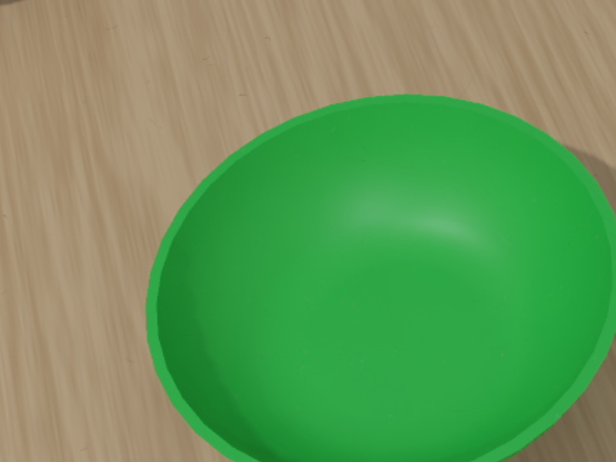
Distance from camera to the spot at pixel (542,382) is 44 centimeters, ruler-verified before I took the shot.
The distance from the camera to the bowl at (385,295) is 48 centimeters.
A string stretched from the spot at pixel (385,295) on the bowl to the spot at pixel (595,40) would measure 12.6 centimeters.
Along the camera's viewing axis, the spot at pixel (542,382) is 44 centimeters out.
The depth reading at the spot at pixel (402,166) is 48.9 centimeters.
